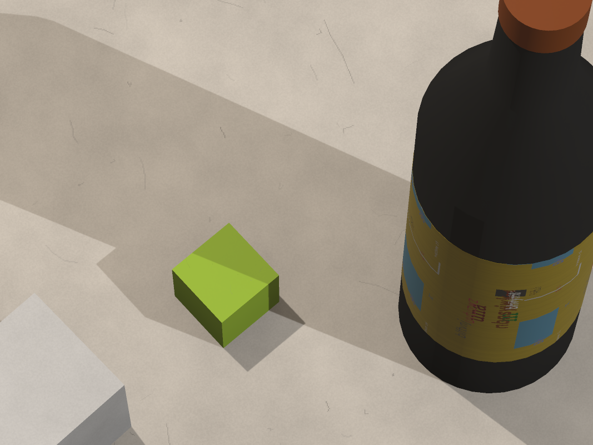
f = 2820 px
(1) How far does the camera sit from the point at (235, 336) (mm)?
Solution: 1193
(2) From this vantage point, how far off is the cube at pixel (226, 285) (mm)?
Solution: 1170
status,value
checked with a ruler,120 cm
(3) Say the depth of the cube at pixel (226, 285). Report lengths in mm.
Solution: 1200
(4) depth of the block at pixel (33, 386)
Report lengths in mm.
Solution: 1158
